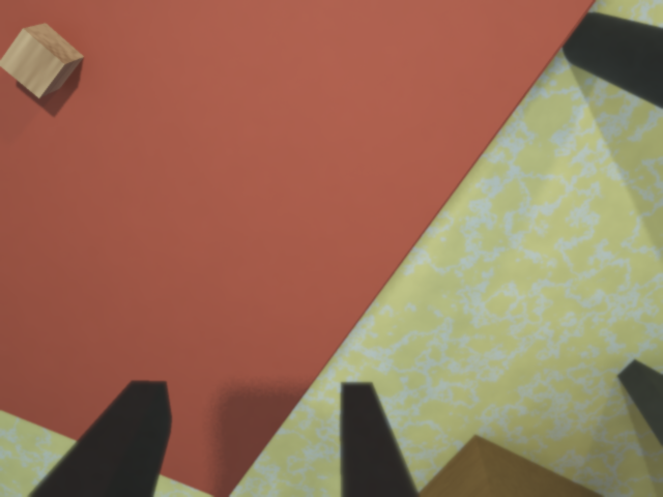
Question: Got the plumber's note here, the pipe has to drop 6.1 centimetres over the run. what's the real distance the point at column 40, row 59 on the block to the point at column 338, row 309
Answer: 18.2 centimetres

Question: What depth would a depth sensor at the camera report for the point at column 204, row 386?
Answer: 34 centimetres

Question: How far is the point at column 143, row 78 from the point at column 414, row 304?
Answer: 102.8 centimetres

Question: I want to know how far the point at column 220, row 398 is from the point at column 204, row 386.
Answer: 1.2 centimetres

